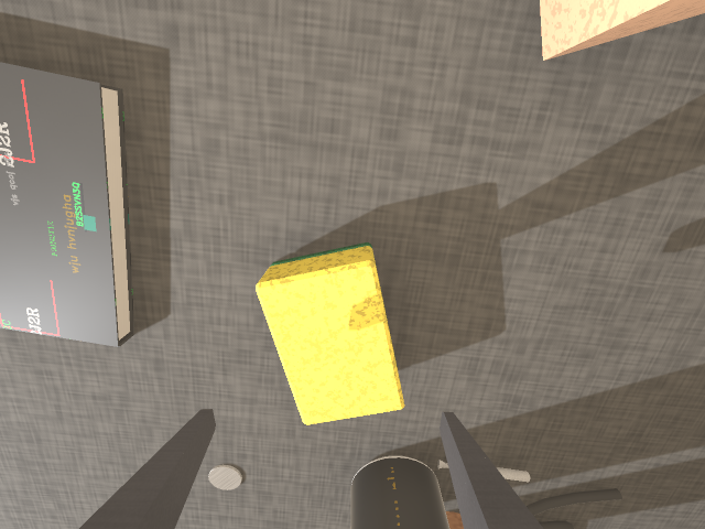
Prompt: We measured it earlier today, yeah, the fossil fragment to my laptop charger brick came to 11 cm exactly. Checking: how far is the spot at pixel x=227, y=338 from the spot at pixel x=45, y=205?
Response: Around 11.4 cm.

